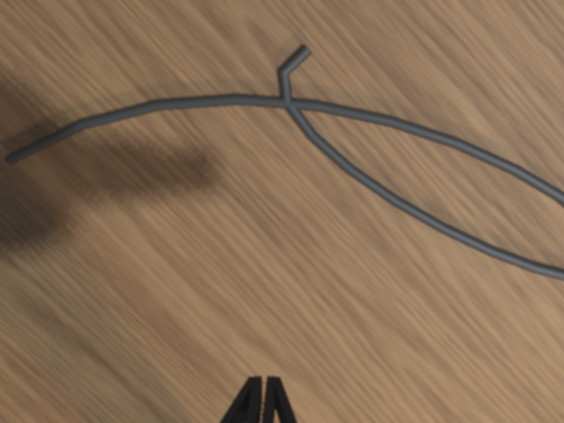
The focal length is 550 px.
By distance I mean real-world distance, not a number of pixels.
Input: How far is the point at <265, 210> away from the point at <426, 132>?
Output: Estimated: 99 mm.
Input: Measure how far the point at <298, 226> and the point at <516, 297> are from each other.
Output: approx 128 mm
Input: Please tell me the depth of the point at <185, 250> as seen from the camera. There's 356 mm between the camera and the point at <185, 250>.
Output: 356 mm from the camera.
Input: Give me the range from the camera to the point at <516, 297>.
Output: The camera is 323 mm from the point at <516, 297>.
